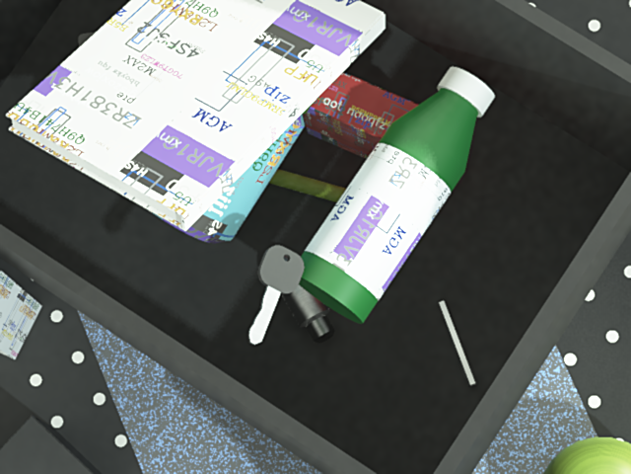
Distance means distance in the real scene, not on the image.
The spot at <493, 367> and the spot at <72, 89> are 30.5 cm apart.
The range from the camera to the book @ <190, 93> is 112.6 cm.
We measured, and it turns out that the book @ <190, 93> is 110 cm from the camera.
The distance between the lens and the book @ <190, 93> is 110 cm.
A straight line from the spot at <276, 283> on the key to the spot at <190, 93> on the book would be 11 cm long.
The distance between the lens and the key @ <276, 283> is 111.2 cm.
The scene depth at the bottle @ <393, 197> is 112.2 cm.
